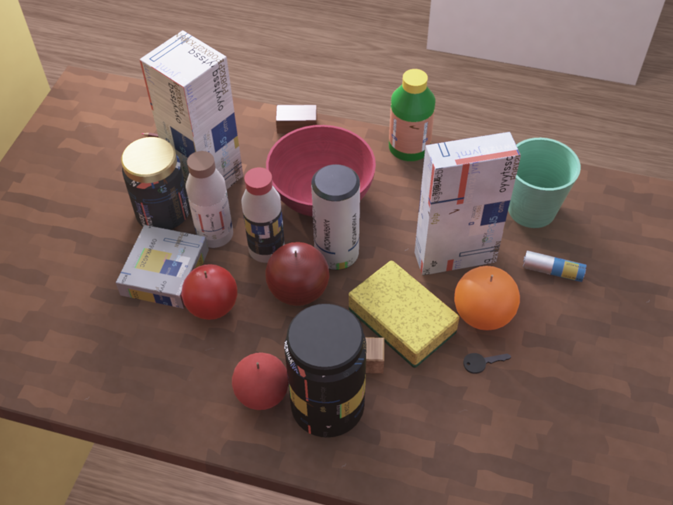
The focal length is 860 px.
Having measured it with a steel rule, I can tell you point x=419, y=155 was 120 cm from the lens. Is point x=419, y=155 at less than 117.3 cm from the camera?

No.

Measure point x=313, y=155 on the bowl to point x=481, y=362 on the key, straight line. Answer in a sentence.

I get 37.7 cm.

